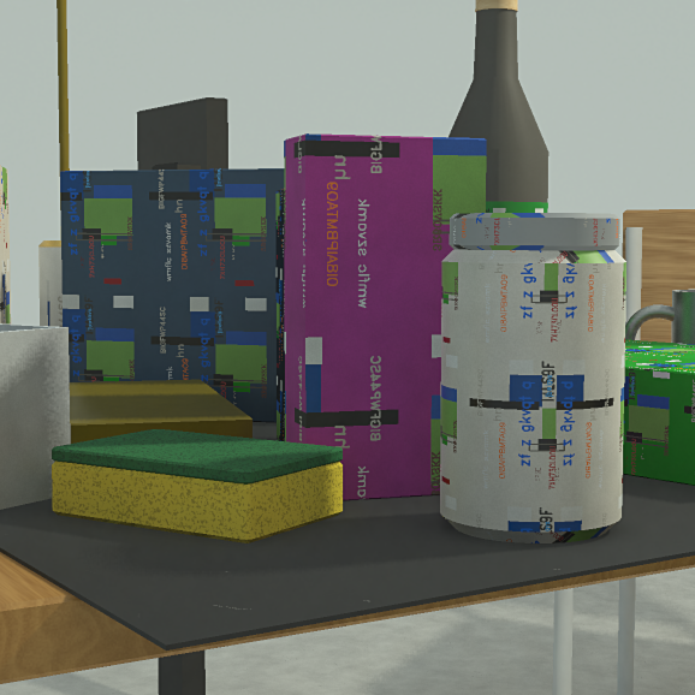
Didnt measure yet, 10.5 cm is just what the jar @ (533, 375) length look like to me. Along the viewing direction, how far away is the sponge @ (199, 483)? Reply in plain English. Around 56.4 cm.
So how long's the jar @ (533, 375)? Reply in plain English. It measures roughly 13.3 cm.
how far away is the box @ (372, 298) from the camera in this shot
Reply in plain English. Approximately 64 cm.
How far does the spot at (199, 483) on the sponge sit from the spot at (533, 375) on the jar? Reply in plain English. ~14.4 cm
